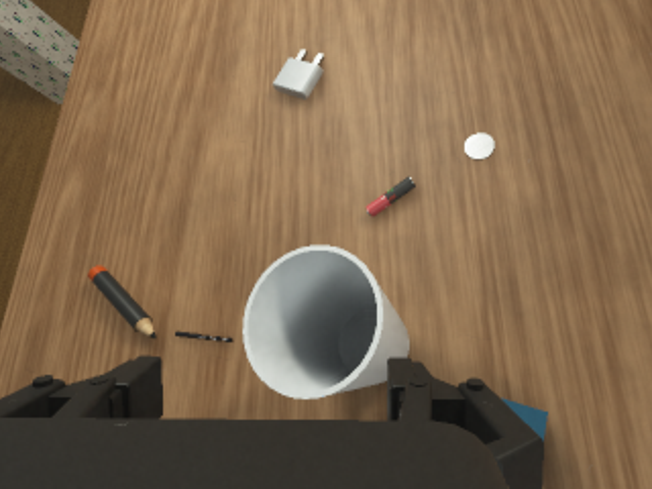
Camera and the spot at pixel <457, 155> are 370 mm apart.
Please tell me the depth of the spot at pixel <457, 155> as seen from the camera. 370 mm
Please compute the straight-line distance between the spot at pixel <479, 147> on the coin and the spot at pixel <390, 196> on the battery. 84 mm
